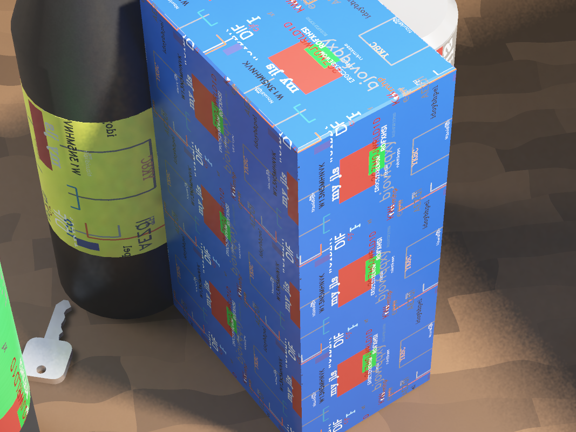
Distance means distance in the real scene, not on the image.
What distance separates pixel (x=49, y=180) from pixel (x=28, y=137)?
About 12.4 centimetres.
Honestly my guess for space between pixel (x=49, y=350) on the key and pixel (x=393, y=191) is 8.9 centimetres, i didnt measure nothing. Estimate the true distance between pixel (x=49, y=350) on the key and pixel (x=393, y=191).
About 18.3 centimetres.
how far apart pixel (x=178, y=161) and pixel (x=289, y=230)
About 7.4 centimetres.
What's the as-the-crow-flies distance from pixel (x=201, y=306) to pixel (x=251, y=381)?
About 3.6 centimetres.
